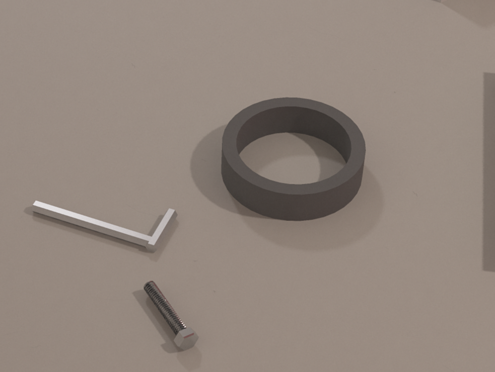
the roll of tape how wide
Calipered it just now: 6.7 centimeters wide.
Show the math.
Actual size = 6.7 cm (from the question)
Answer: 6.7 cm
